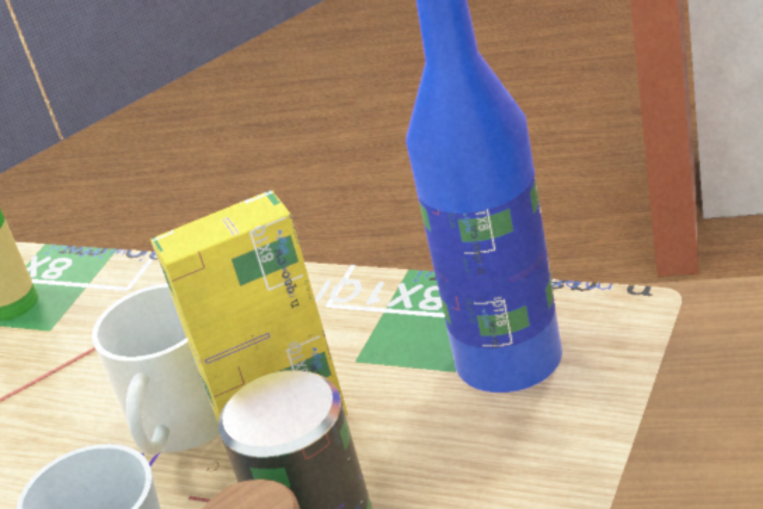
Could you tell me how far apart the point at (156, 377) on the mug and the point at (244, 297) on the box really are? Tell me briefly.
The distance is about 0.1 meters.
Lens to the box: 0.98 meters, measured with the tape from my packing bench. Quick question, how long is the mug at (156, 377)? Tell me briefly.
0.13 meters.
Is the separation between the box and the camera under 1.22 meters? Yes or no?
yes
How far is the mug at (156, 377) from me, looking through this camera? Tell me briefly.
The camera is 1.03 meters from the mug at (156, 377).
